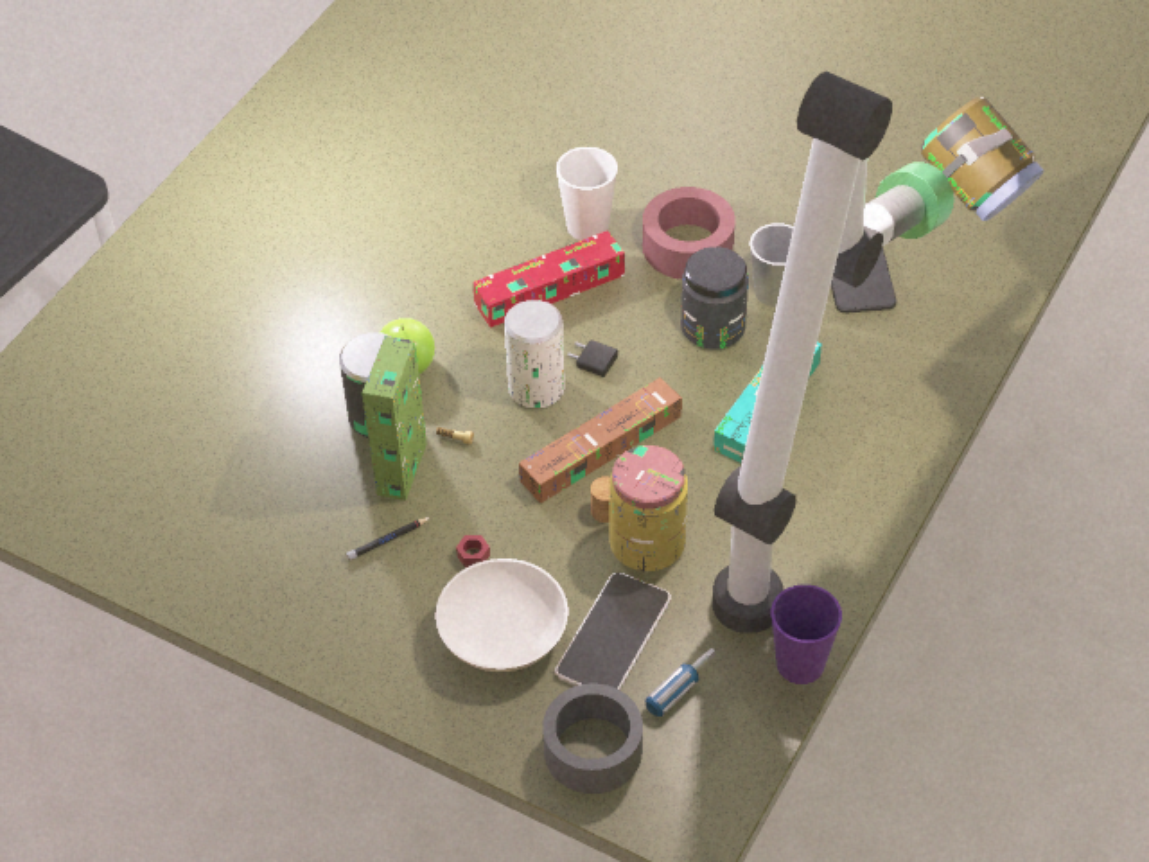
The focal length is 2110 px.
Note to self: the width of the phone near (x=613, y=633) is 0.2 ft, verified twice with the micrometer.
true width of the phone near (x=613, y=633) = 0.2 ft.
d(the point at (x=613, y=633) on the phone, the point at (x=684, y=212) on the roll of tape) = 1.8 ft.
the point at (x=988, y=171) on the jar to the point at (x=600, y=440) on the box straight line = 1.5 ft.
